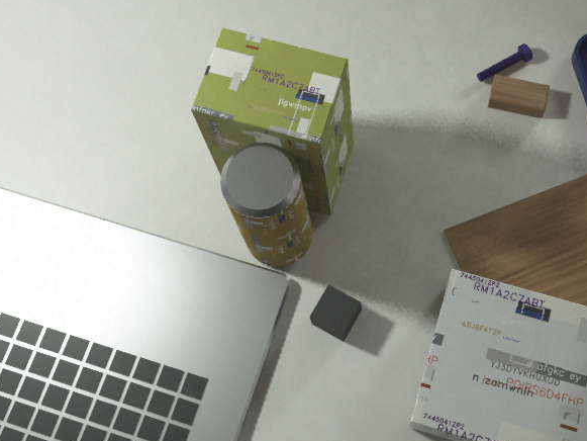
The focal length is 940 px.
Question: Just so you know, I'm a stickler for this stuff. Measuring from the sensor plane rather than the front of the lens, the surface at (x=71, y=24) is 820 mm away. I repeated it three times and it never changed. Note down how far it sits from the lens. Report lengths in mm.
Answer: Depth: 820 mm.

